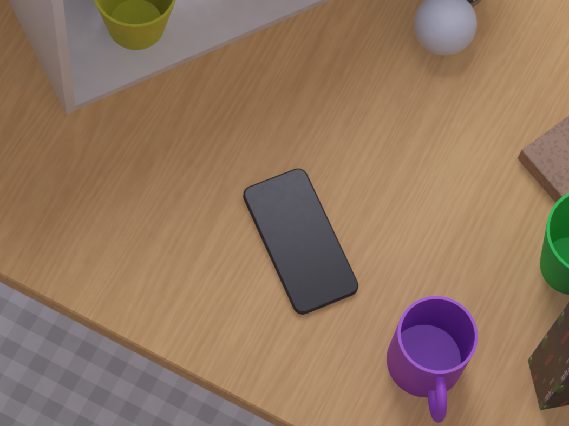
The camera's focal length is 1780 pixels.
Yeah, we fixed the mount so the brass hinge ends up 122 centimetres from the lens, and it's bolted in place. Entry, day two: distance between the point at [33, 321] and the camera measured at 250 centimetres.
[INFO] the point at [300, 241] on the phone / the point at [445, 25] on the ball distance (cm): 25
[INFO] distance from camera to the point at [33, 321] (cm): 250
